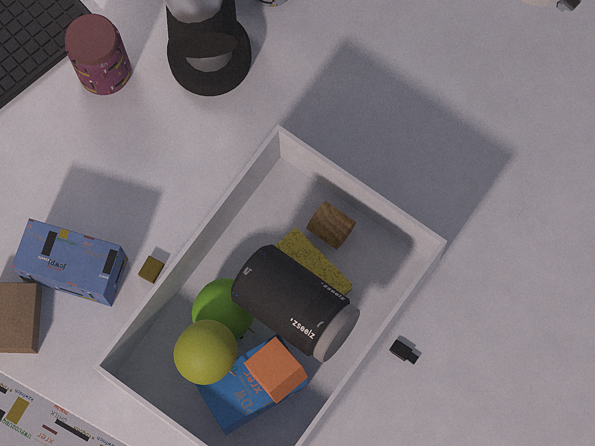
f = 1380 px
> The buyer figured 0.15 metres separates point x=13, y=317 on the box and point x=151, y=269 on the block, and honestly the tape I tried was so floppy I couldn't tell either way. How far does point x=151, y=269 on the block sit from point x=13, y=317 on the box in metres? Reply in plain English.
Measured in 3D, the distance from point x=13, y=317 on the box to point x=151, y=269 on the block is 0.19 metres.
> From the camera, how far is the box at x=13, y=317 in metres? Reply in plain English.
Along the camera's viewing axis, the box at x=13, y=317 is 1.77 metres out.
